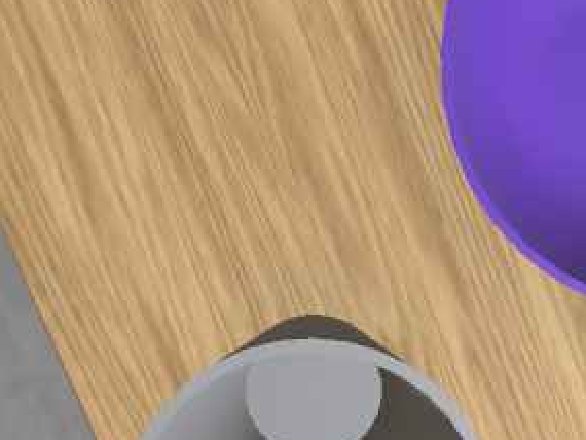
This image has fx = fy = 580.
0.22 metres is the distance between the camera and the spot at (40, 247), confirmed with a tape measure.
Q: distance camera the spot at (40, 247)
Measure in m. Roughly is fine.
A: 0.22 metres.
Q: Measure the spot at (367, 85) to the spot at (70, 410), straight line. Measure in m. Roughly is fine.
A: 0.67 metres.
